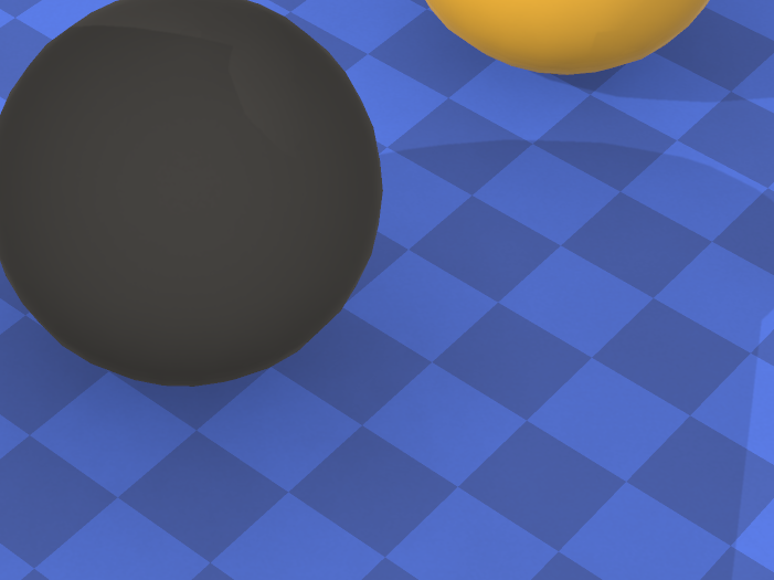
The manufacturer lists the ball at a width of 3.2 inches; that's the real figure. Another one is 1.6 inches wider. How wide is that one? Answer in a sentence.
That would be 4.8 inches.

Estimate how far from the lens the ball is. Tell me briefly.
18 inches from the camera.

